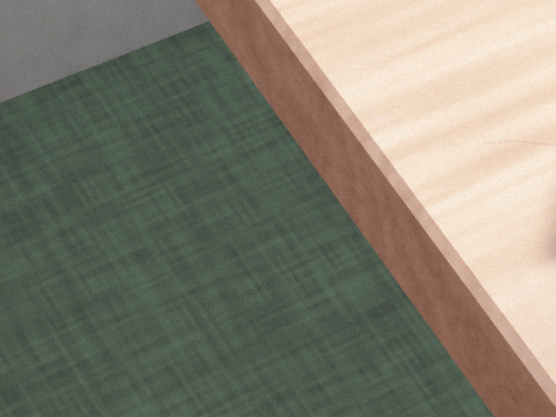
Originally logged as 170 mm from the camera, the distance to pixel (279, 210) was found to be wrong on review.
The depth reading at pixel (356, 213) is 482 mm.
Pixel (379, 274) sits 1184 mm from the camera.
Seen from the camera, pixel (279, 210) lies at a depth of 1205 mm.
